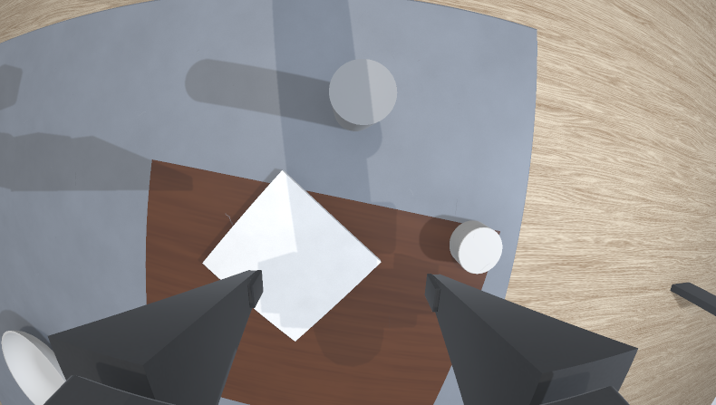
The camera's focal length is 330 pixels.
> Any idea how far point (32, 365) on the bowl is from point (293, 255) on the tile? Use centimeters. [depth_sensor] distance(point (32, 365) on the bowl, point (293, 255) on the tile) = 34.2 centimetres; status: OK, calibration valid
34.2 centimetres.
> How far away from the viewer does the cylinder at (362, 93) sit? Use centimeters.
11.4 centimetres.
